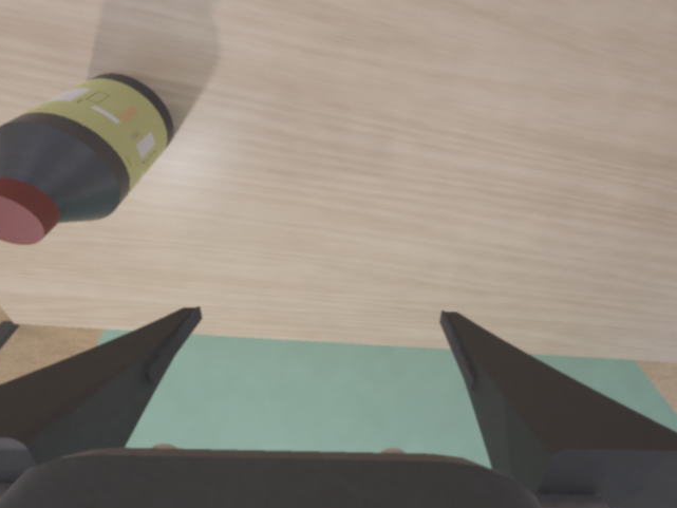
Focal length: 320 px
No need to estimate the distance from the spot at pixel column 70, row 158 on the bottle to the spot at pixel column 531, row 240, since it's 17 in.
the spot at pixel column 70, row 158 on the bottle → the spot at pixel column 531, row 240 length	17 in
